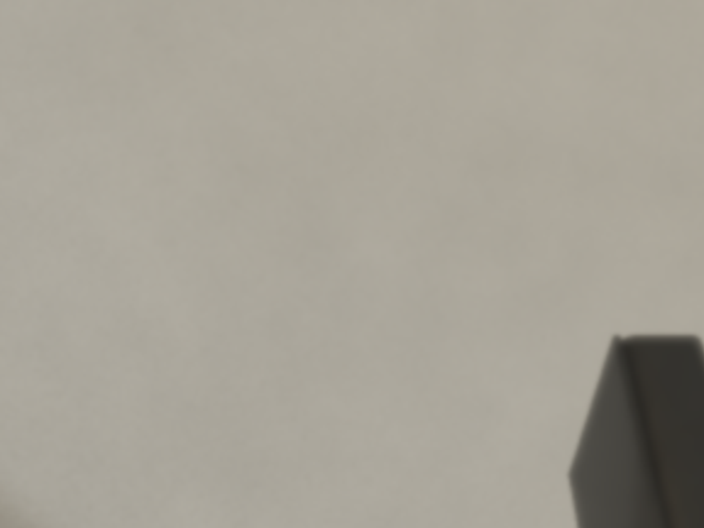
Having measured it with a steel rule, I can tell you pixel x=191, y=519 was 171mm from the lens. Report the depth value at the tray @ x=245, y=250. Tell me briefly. 154mm from the camera.
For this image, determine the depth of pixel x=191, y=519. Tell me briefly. According to the information above, 171mm.
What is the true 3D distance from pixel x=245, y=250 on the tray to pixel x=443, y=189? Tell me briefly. Straight line: 26mm.
